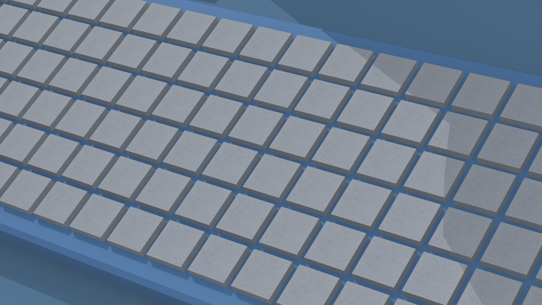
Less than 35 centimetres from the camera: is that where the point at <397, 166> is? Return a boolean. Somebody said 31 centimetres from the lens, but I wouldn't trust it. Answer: false
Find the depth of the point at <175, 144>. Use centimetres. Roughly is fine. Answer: 46 centimetres
